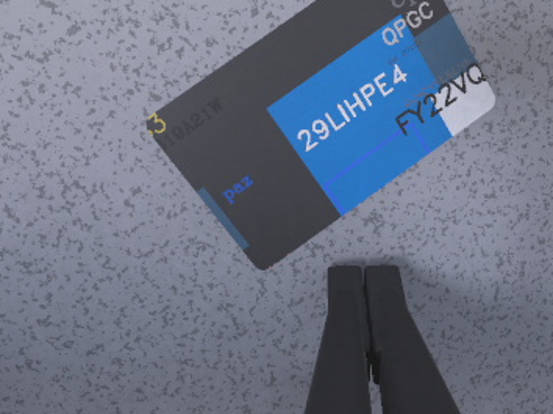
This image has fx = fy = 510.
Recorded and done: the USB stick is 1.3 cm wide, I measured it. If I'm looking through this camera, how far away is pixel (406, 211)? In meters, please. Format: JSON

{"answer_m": 0.152}

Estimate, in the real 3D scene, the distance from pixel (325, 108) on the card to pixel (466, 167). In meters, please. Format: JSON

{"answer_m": 0.048}

